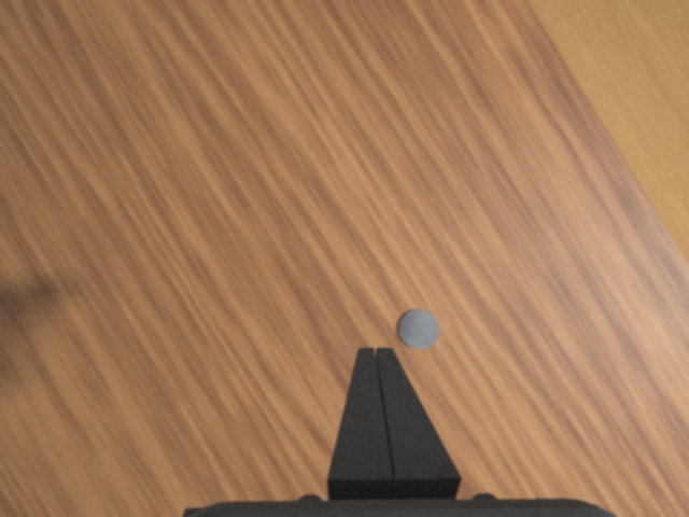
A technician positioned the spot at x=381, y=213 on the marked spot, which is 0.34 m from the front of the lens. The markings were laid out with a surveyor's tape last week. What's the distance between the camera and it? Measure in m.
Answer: Using the given value, 0.34 m.
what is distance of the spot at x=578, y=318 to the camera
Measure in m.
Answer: Depth: 0.338 m.
